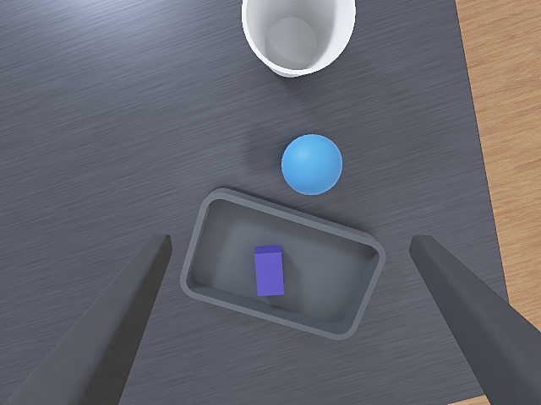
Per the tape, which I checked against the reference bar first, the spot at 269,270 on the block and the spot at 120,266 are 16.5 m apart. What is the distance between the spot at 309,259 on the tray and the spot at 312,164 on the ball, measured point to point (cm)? It's about 12 centimeters.
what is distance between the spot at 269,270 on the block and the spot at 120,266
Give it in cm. That 16.5 m doesn't fit this picture. I'd estimate 16.5 centimeters.
